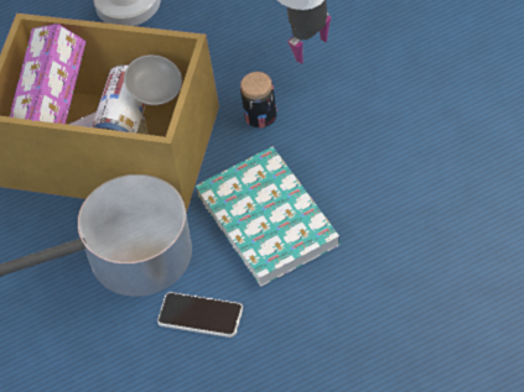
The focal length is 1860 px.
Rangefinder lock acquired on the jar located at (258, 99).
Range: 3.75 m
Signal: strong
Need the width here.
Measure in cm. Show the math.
Depth = 375.0 cm (given)
Edges: (242, 102), (274, 97)
Size in the image = sqrt((274 - 242)^2 + (102 - 97)^2) = 32 px
True size = depth * size in the image / focal length = 375.0 * 32 / 1860 = 6.5 cm
